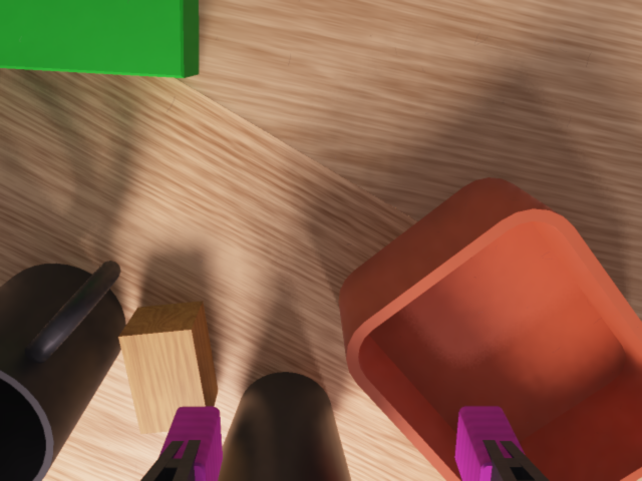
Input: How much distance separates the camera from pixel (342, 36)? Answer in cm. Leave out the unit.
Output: 29.5
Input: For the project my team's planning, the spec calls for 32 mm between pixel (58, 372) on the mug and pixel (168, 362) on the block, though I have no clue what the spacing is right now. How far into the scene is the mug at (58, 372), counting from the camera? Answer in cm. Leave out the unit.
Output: 25.7
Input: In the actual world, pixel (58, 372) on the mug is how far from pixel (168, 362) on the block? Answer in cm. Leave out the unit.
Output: 6.2
